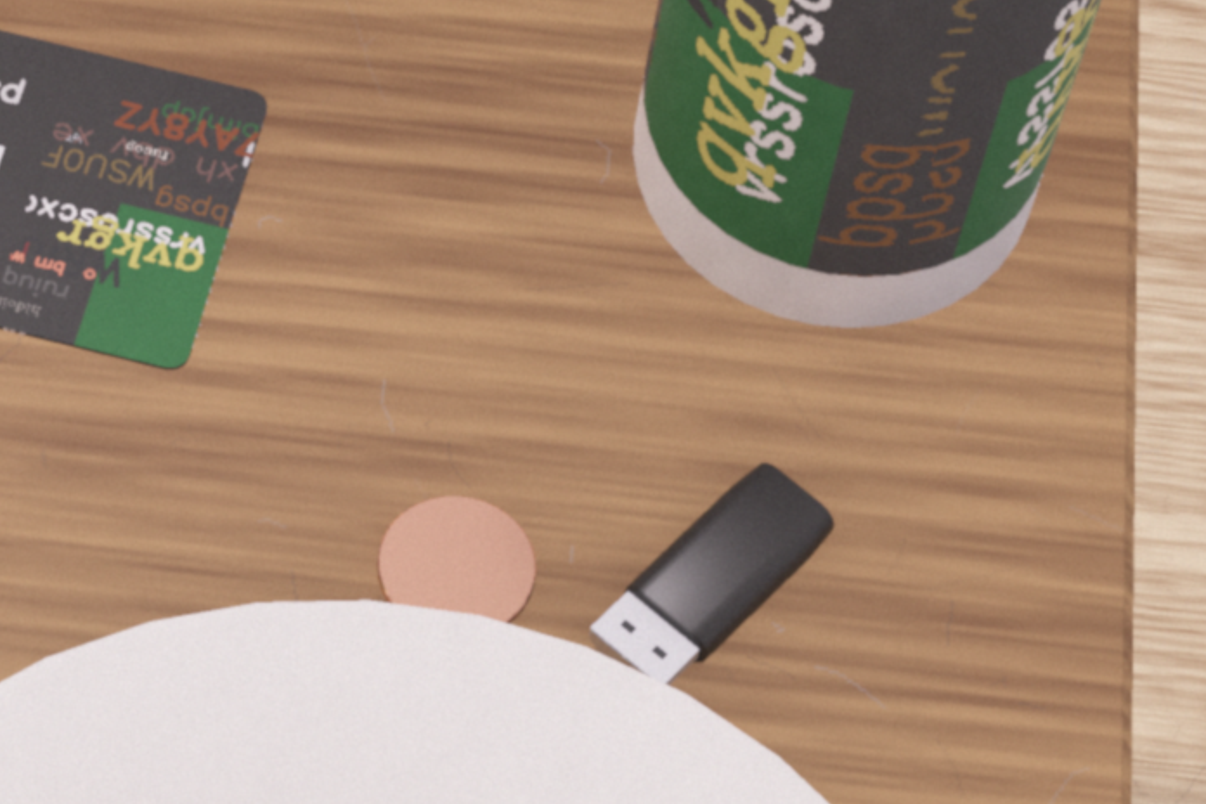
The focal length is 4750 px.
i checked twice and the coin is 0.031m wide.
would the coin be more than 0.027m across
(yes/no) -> yes
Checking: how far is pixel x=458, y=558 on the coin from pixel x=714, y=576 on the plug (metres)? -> 0.052m
